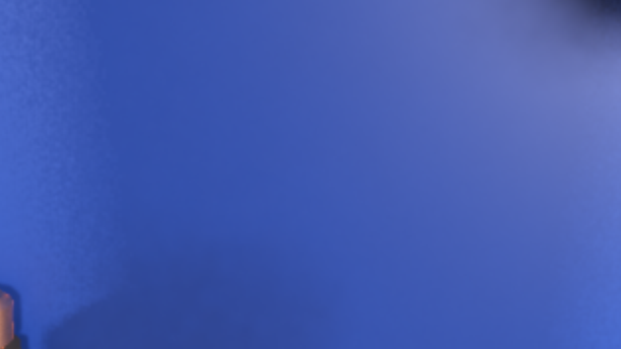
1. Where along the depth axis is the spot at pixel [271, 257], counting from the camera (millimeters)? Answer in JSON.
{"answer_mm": 176}
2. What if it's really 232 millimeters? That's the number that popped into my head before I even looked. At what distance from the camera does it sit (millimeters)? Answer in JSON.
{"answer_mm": 176}
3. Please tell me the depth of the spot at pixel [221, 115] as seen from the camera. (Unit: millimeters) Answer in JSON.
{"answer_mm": 166}
